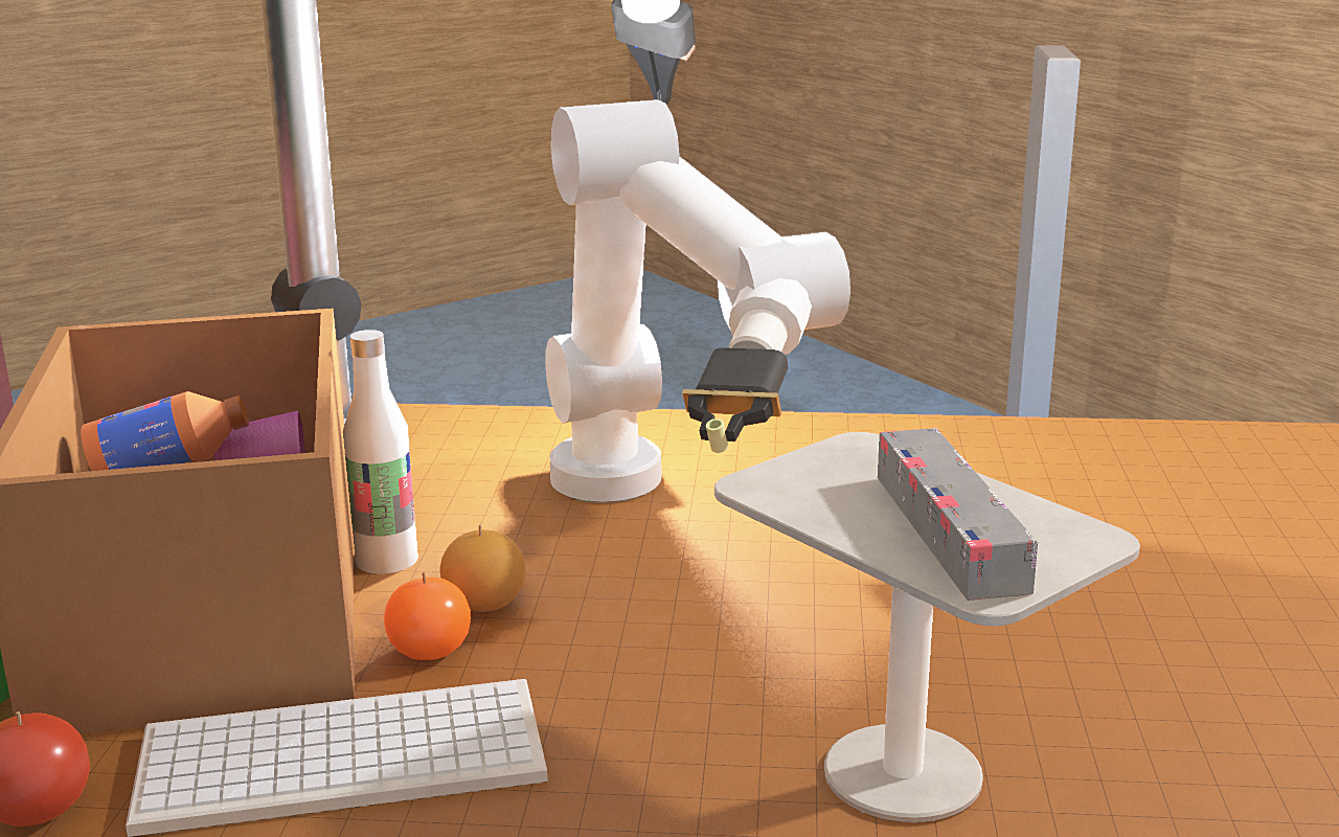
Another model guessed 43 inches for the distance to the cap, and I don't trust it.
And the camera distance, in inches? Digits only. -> 50.9
